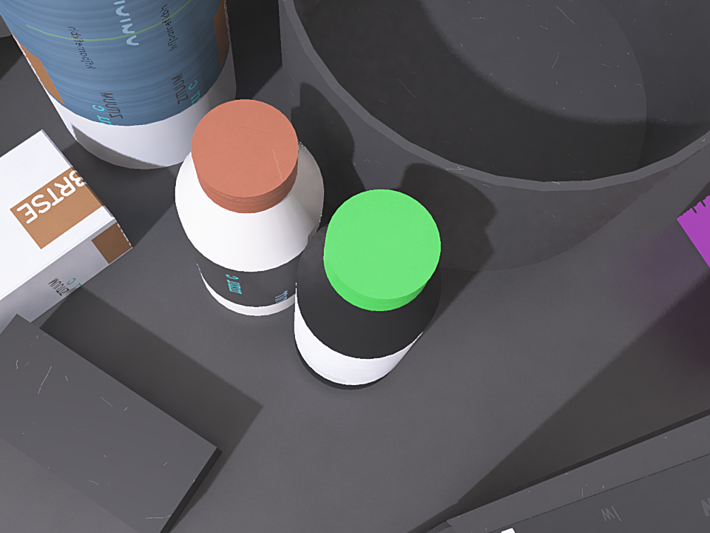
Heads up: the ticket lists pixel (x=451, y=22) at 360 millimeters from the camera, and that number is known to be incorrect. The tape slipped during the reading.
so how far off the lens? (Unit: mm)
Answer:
about 359 millimeters
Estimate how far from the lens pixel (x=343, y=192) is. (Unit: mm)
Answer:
about 307 millimeters
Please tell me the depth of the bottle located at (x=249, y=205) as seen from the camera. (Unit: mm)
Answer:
about 224 millimeters
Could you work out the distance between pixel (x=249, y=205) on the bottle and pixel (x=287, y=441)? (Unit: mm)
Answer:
about 117 millimeters
